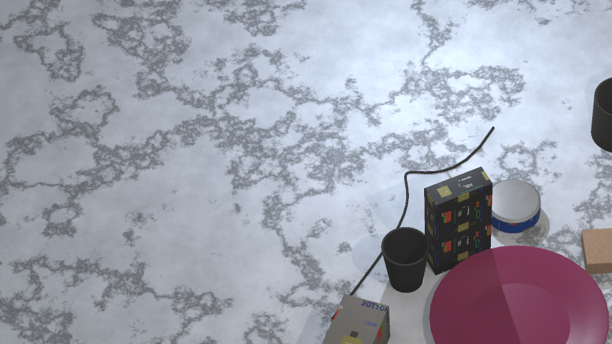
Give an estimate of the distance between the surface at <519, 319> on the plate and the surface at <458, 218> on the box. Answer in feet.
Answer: 0.6
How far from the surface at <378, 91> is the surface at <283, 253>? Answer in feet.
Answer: 1.2
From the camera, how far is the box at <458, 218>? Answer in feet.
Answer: 9
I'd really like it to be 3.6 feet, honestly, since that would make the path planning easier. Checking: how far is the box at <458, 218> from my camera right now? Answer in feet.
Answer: 9
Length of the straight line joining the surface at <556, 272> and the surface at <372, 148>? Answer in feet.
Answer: 1.2
